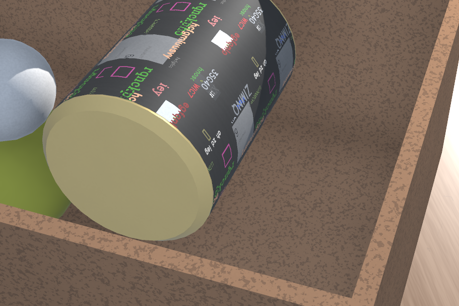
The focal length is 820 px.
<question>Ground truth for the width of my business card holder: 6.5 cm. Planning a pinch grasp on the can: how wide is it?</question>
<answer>Probably around 7.2 cm.</answer>
